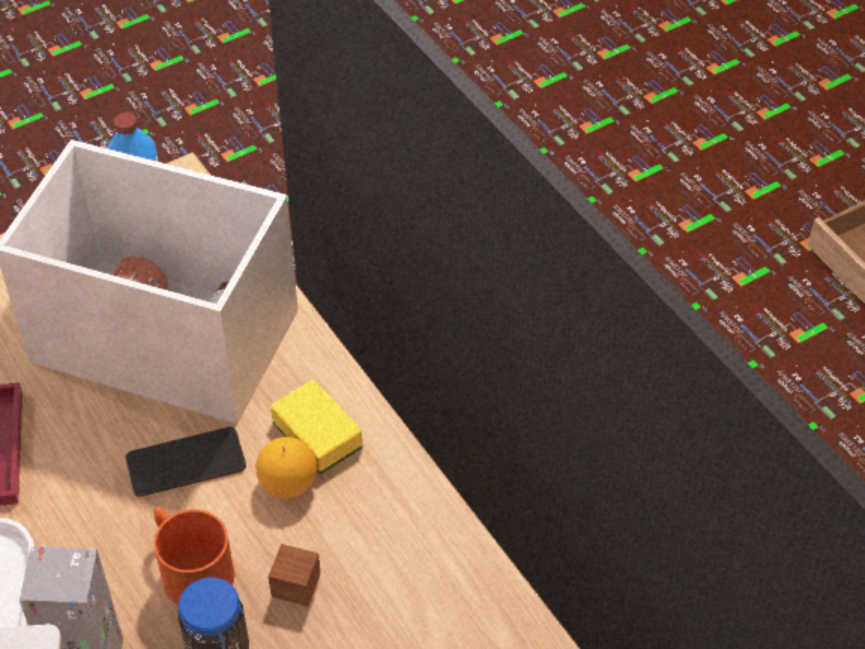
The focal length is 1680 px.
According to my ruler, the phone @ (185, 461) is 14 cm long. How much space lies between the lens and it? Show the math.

True size = 14.0 cm (your figure)
Endpoints: (129, 475), (241, 447)
Apparent size = √((241 - 129)² + (475 - 447)²) = 115 px
Depth = focal length × true size / apparent size = 1680 × 14.0 / 115 = 204.5 cm
